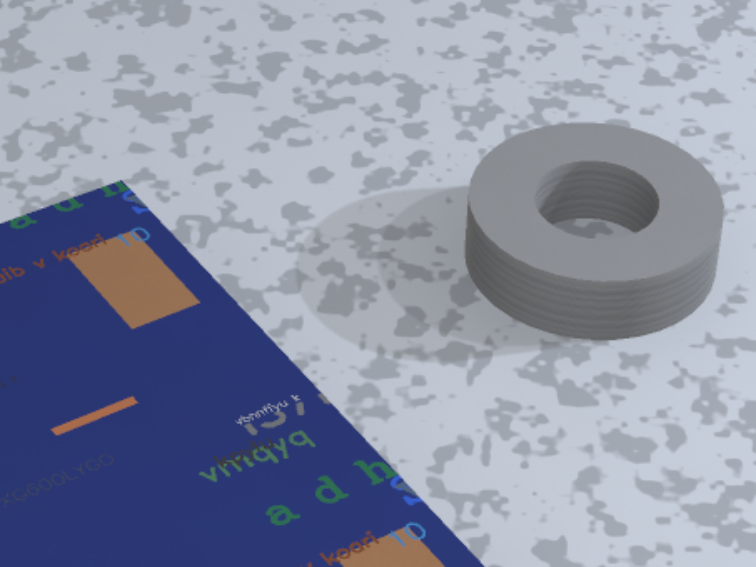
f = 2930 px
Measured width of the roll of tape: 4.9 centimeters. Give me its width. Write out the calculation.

True size = 4.9 cm (given)
There's nothing to calculate: the width is 4.9 cm.
